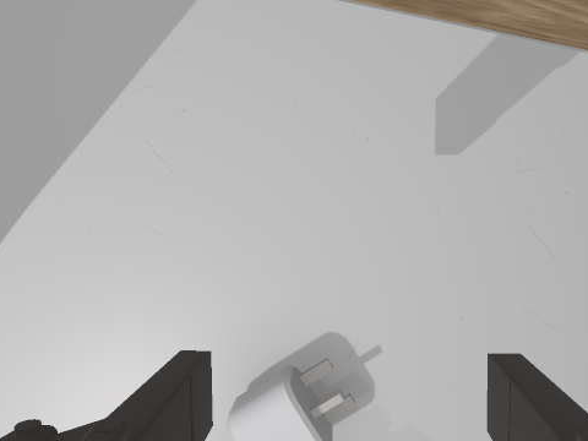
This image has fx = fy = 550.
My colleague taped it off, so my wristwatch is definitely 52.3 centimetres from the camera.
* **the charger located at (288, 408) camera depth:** 25.5 centimetres
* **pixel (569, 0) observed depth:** 90.6 centimetres
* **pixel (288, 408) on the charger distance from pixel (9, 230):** 17.9 centimetres
